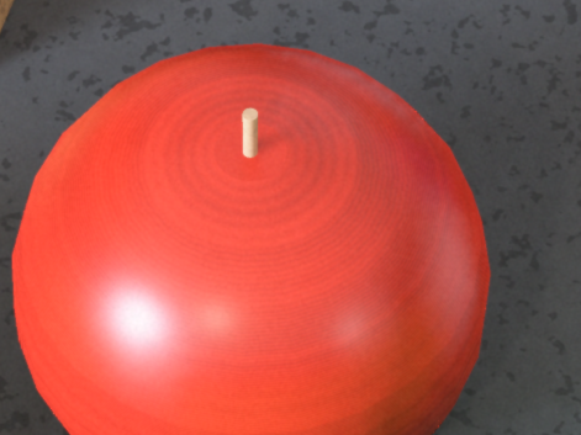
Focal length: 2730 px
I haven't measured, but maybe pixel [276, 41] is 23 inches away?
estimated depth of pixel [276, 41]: 22 inches.
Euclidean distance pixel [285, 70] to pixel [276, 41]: 4 inches.
